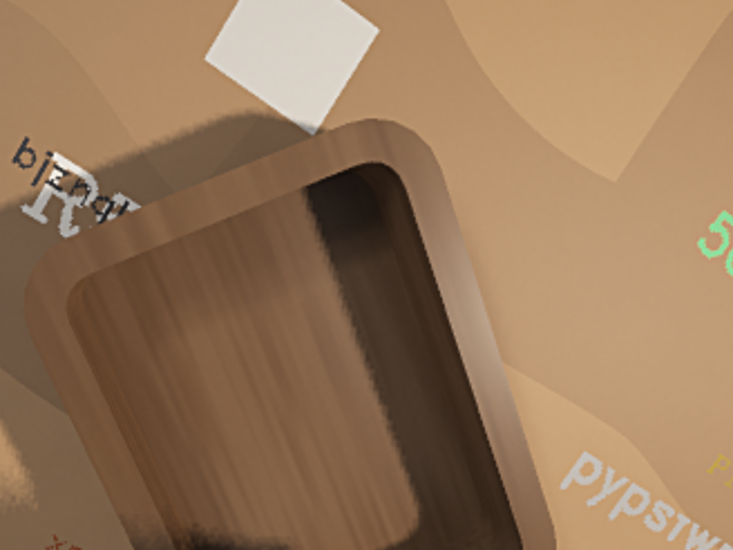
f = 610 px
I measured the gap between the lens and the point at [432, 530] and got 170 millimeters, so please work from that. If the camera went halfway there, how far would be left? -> 85 millimeters.
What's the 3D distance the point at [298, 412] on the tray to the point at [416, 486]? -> About 40 millimeters.
